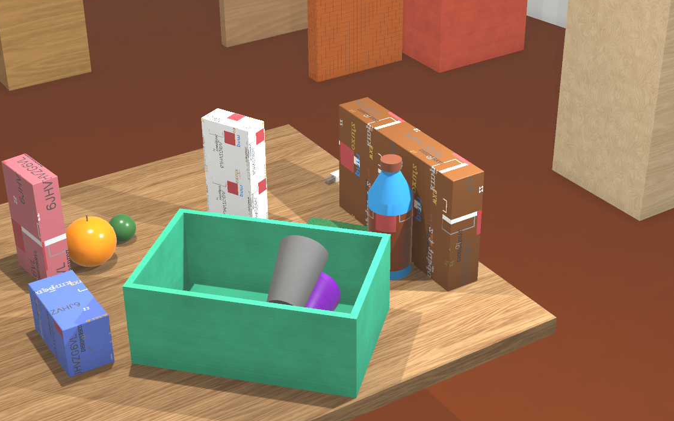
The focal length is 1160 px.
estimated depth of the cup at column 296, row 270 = 1.47 m
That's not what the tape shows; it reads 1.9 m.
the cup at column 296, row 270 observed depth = 1.9 m
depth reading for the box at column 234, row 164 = 2.22 m
